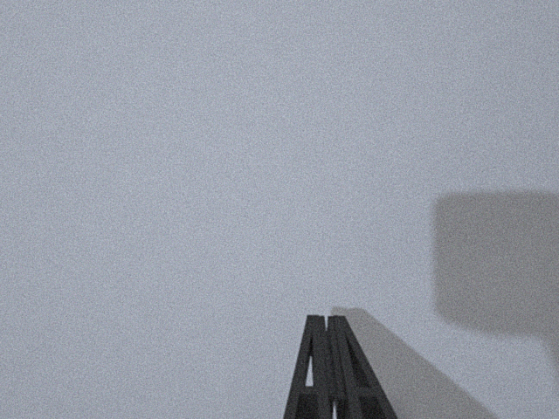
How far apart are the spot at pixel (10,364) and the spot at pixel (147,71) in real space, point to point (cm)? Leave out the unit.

14.9

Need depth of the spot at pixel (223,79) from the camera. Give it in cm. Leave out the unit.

13.8

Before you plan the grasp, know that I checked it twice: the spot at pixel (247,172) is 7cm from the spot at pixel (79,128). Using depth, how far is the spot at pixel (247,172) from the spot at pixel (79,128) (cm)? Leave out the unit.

7

